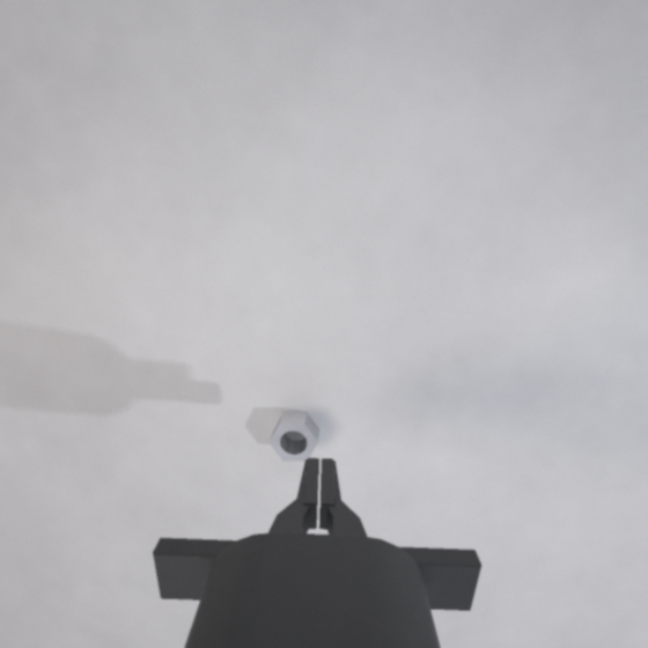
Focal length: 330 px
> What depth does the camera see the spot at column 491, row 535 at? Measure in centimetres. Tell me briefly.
22cm or so.
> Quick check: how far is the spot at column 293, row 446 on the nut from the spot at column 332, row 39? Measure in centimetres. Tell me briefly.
Approximately 21cm.
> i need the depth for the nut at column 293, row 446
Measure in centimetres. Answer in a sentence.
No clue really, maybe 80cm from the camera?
It's about 21cm away.
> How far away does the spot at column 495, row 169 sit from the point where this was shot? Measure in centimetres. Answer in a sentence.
I'd say 16cm.
